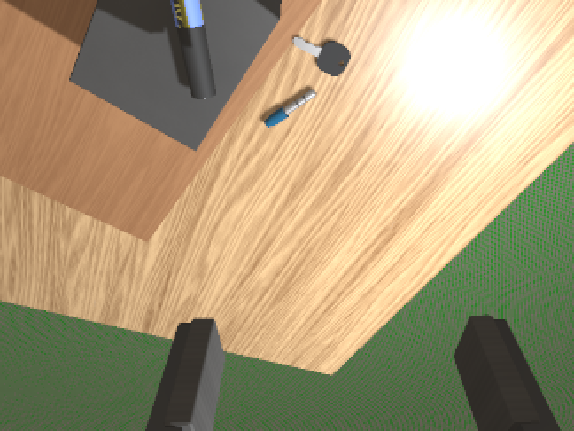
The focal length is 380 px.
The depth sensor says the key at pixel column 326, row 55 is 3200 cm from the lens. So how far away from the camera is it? It looks closer to 28.9 cm, so I'd double-check that 3200 cm.
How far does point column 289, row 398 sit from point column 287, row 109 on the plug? 243.8 cm
